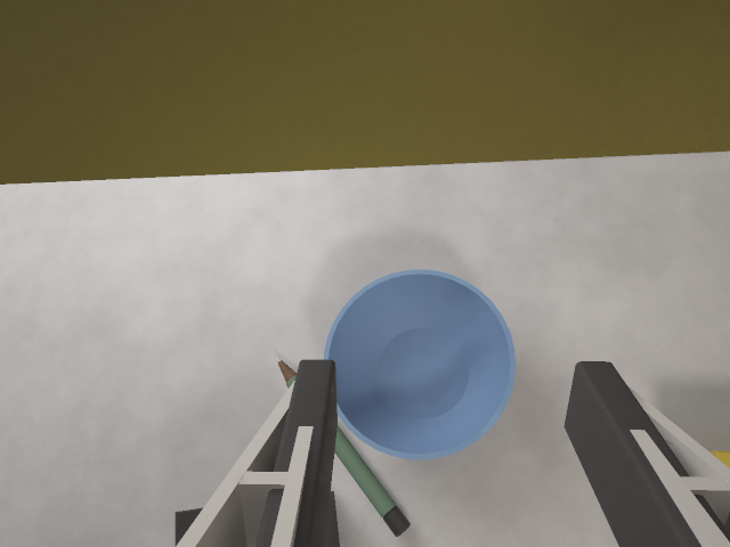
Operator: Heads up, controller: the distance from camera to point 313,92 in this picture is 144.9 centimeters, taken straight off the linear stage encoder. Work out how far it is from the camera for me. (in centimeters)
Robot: 144.9
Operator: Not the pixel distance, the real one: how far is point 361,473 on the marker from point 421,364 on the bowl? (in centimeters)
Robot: 7.7
